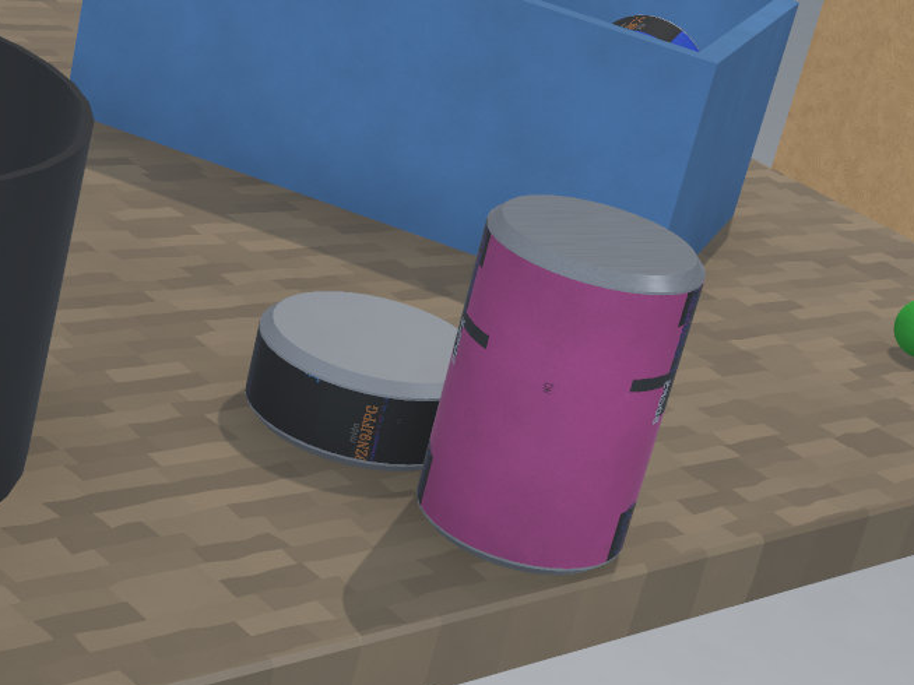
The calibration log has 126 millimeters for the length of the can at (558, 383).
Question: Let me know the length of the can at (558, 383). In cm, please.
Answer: 12.6 centimeters.

